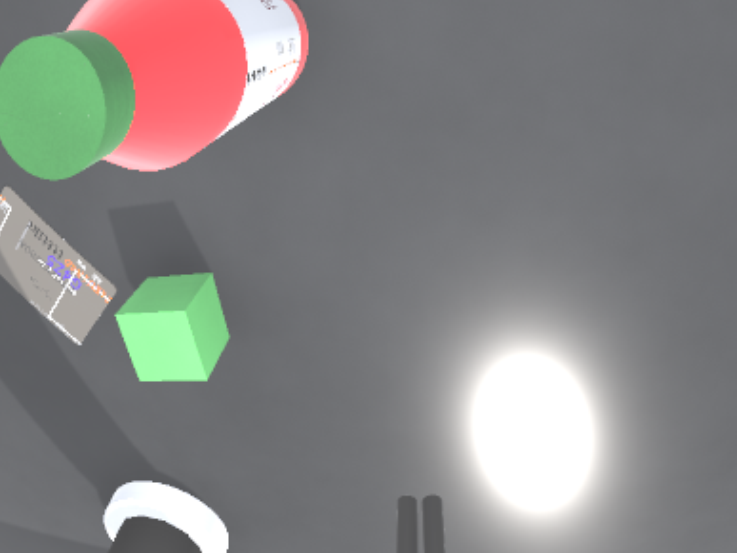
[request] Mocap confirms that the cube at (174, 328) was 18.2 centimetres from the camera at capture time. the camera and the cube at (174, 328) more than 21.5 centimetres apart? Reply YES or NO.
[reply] NO
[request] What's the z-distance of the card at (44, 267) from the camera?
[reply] 20.9 centimetres
